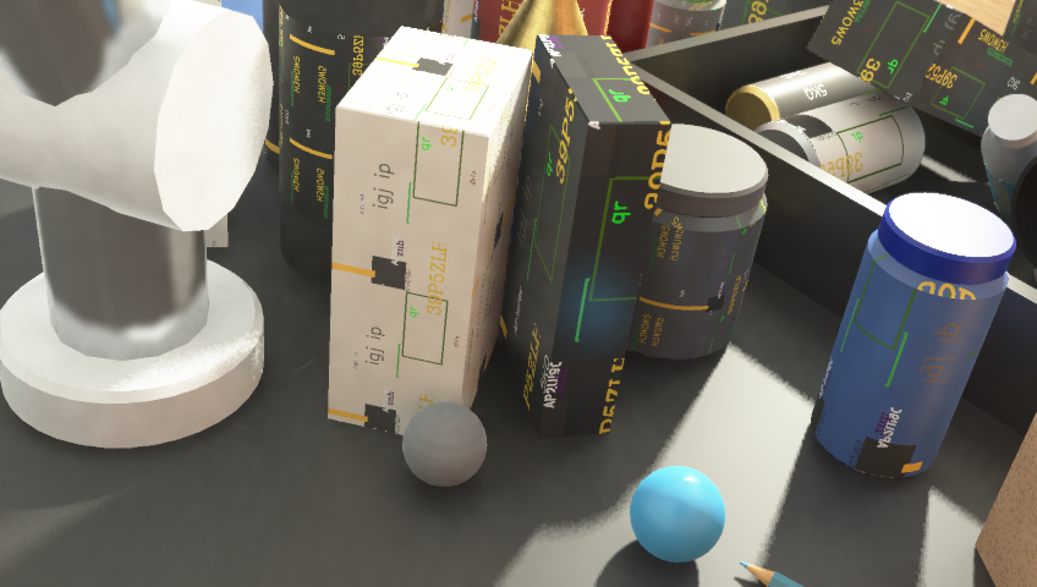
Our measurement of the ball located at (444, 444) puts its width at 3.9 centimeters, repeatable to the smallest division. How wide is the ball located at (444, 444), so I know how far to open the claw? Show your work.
Actual span ≈ 3.9 cm (your figure)
There's nothing to calculate: the width is 3.9 cm.
